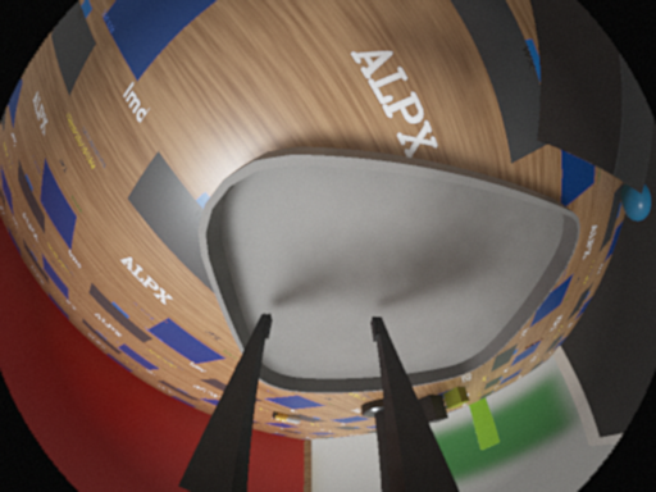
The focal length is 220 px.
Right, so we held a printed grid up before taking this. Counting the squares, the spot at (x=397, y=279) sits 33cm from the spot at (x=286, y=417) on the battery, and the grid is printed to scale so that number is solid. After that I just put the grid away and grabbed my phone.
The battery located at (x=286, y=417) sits 27.6cm from the camera.
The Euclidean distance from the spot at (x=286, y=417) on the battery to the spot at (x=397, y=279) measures 33cm.
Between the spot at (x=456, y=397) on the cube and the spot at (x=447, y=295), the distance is 27.5cm.
